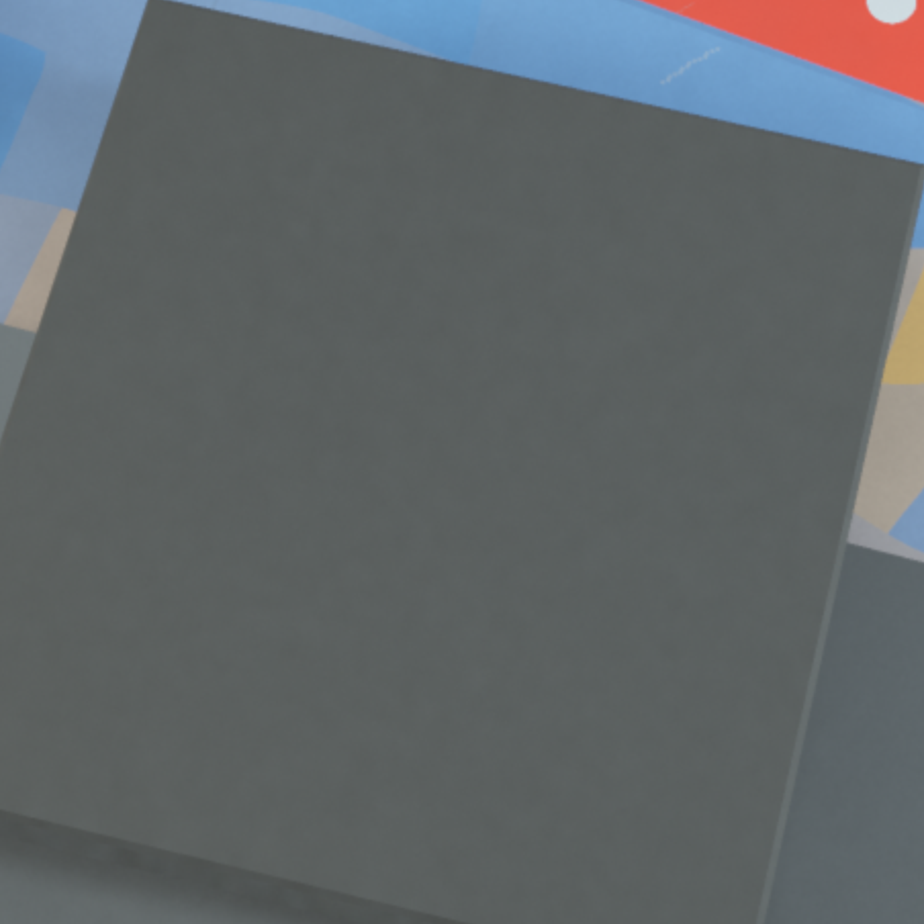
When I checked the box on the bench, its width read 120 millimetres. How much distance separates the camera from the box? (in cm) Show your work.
True span = 12.0 cm, as given
Edges: (14, 397), (834, 590)
Span in the image = sqrt((834 - 14)^2 + (590 - 397)^2) = 842 px
Focal length ≈ 2420 px
Distance from the camera = focal length * true span / span in the image = 2420 * 12.0 / 842 = 34.5 cm
